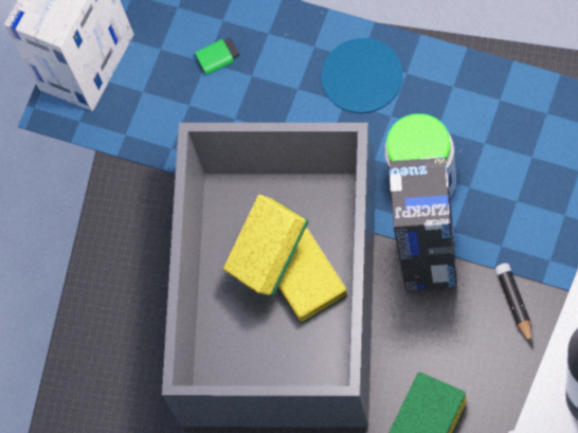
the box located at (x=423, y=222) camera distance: 2.03m
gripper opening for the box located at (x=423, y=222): 0.06m
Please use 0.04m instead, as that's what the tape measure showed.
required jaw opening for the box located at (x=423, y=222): 0.04m
